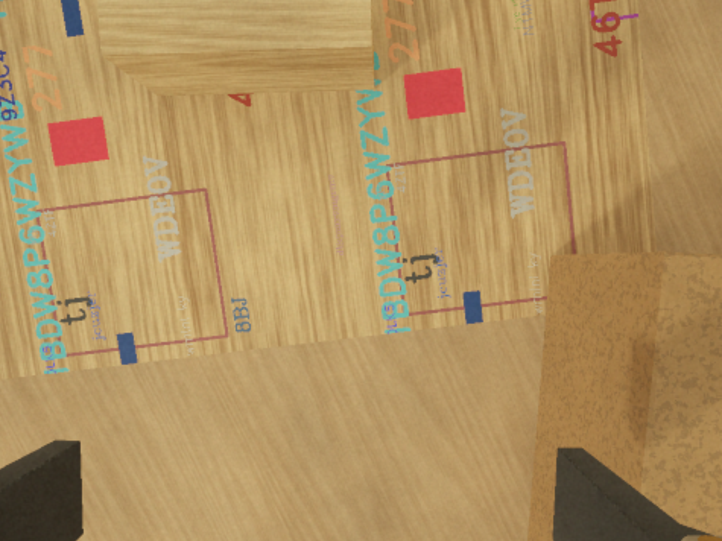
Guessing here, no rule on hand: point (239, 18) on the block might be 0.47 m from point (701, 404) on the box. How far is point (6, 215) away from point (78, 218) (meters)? Roughly 0.031 m in a straight line.
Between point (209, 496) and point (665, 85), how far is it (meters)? Looks like 0.259 m.
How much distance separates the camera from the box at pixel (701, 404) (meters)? Looks like 0.111 m.
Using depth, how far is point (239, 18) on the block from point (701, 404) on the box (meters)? roughly 0.177 m
